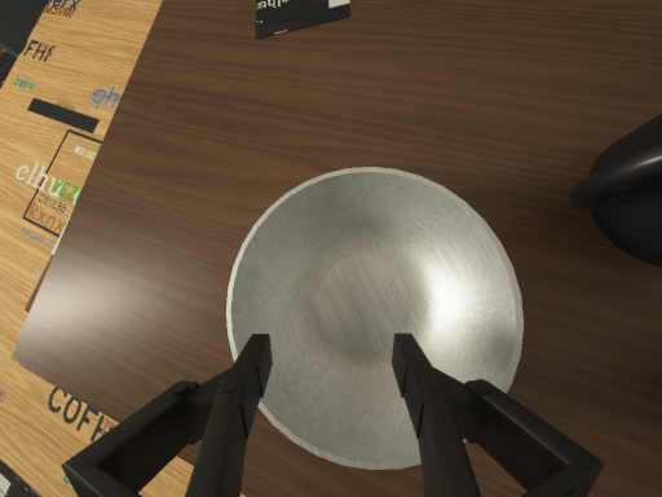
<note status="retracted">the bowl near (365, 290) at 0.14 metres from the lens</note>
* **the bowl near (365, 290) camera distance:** 0.166 metres
